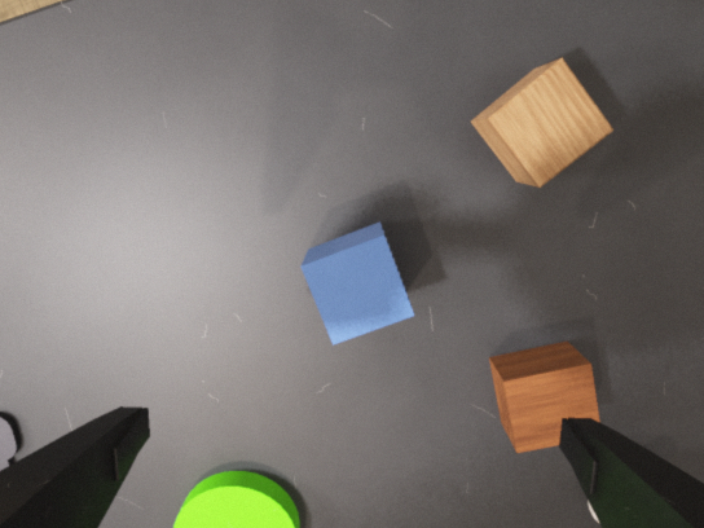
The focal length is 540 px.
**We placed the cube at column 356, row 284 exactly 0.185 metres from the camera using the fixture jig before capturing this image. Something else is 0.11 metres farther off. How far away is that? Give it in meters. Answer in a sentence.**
That comes to 0.295 metres.

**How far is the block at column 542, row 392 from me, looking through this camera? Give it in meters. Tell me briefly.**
0.201 metres from the camera.

